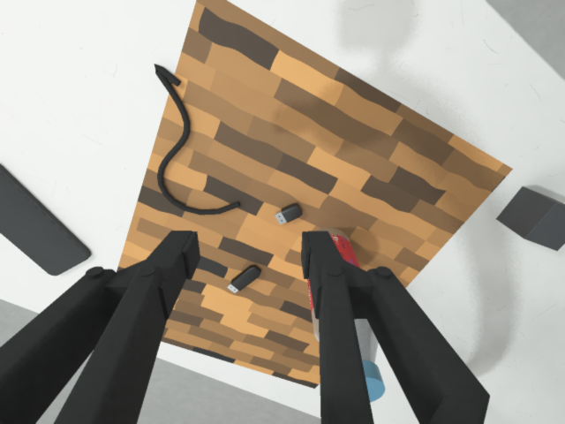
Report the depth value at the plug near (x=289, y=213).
Seen from the camera, the plug near (x=289, y=213) lies at a depth of 321 millimetres.
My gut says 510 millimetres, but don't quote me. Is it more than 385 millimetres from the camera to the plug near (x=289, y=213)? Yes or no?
no
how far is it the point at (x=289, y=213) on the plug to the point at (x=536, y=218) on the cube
Straight-line distance, the point at (x=289, y=213) on the plug to the point at (x=536, y=218) on the cube: 256 millimetres.
